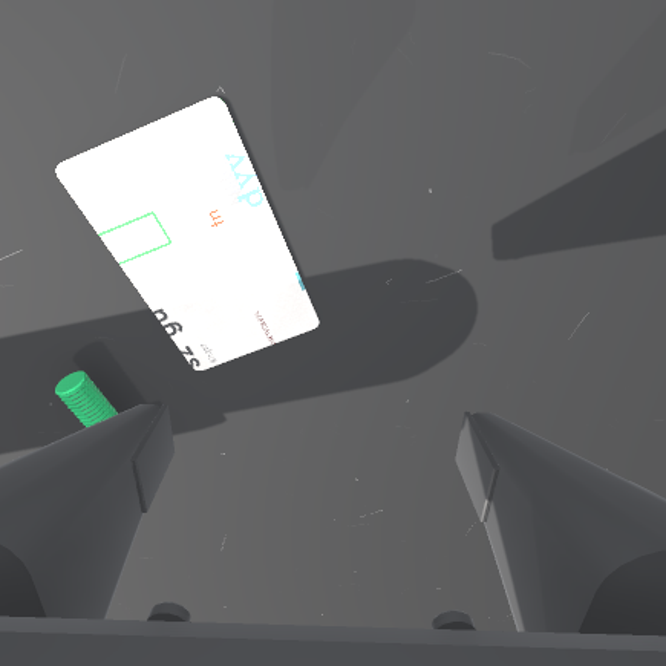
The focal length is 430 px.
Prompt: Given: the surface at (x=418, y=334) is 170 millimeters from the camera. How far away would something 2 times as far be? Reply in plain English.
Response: Going by the figure you gave, it's 340 millimeters.

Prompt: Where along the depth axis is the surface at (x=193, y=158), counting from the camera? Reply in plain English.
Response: The distance between the lens and the surface at (x=193, y=158) is 119 millimeters.

